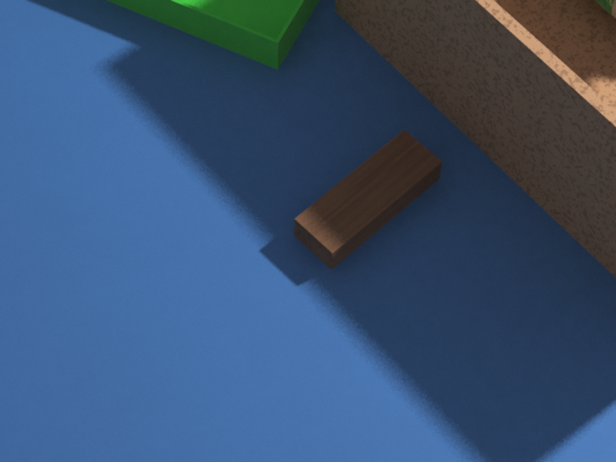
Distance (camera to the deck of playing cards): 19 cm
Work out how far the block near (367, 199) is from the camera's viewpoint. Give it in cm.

96 cm

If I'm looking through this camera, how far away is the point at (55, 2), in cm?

105 cm

